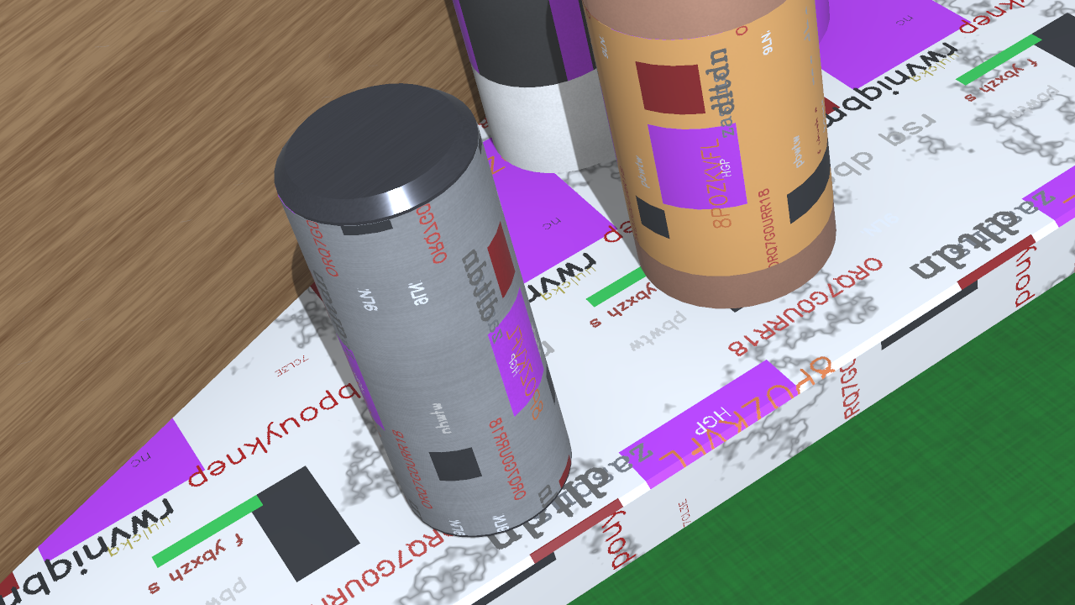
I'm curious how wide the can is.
About 5.1 centimetres
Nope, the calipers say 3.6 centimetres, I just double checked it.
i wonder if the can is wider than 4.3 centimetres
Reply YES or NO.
NO
